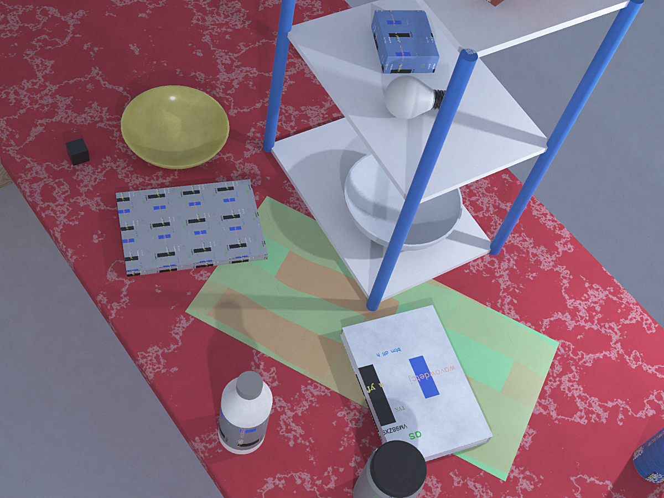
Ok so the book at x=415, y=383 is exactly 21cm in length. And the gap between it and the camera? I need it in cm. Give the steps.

Real span ≈ 21.0 cm (your figure)
Opposite edges: (389, 316), (443, 455)
Apparent span = √((443 − 389)² + (455 − 316)²) = 149 px
Focal length ≈ 870 px
Distance from the camera = focal length × real span / apparent span = 870 × 21.0 / 149 = 122.6 cm
